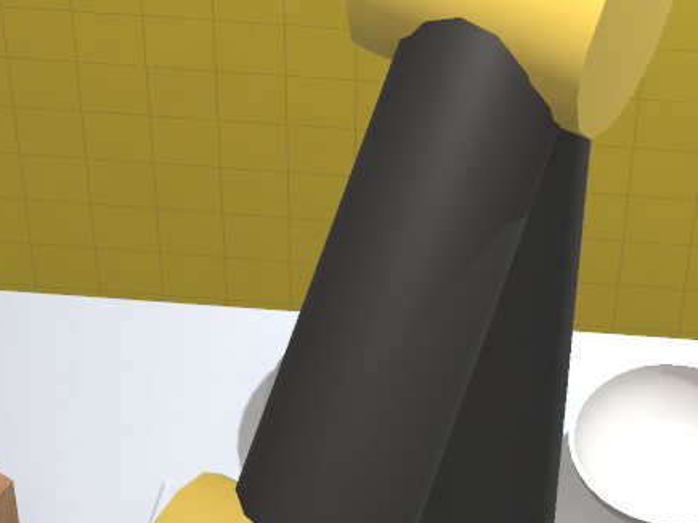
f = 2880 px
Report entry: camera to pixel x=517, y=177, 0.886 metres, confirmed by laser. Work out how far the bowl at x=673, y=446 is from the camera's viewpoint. 1.329 metres
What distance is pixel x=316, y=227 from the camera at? 1.606 metres
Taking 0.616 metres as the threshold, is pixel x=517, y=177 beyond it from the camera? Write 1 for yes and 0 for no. 1
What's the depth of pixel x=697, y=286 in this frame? 1.614 metres
